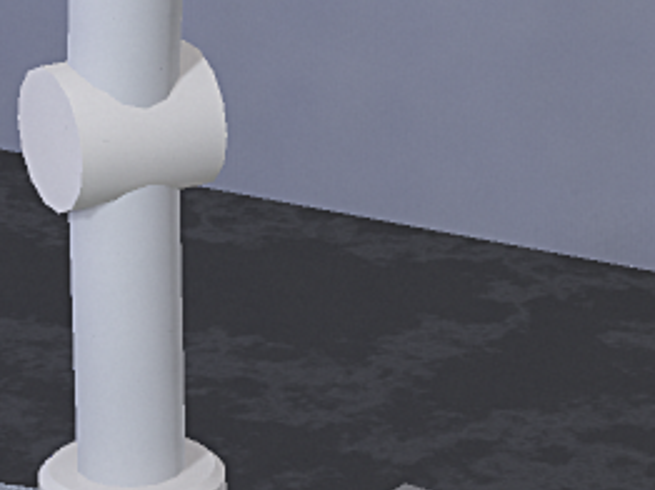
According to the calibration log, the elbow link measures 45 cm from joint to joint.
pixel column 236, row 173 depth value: 451 cm
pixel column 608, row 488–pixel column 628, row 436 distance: 12 cm
